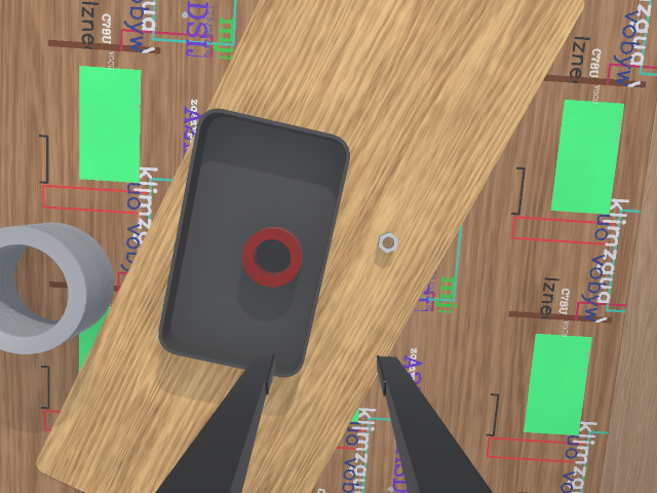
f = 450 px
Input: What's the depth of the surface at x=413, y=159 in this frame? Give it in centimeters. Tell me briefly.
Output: The camera depth at the surface at x=413, y=159 is 39.6 centimetres.
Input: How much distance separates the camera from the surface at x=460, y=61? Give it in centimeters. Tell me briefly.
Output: The surface at x=460, y=61 sits 38.7 centimetres from the camera.
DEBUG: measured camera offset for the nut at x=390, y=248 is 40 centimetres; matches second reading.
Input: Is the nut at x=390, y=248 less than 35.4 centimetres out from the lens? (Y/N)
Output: N.
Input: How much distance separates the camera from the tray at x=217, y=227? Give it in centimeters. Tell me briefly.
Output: The tray at x=217, y=227 sits 40.2 centimetres from the camera.
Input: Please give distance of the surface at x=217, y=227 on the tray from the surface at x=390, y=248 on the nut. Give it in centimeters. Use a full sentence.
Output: The vector from the surface at x=217, y=227 on the tray to the surface at x=390, y=248 on the nut has a length of 15.5 centimetres.
